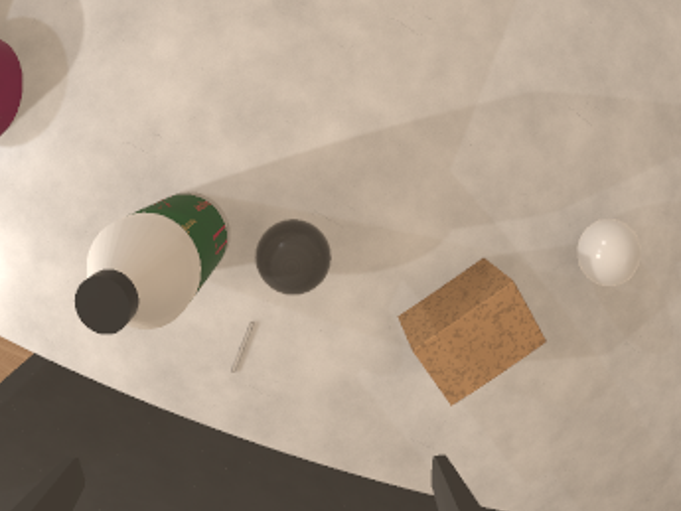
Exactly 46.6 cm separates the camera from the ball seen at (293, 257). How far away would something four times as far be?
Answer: 186.4 cm.
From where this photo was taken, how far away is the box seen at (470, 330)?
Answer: About 47.3 cm.
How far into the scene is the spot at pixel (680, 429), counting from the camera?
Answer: About 64 cm.
